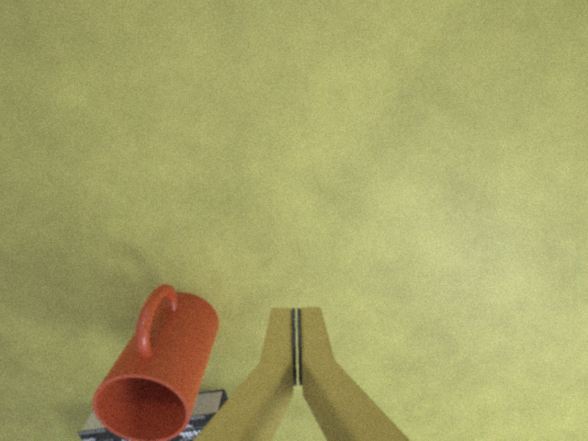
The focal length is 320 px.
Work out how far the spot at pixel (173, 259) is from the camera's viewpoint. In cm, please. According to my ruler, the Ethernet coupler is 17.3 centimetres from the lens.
Approx. 30.9 centimetres
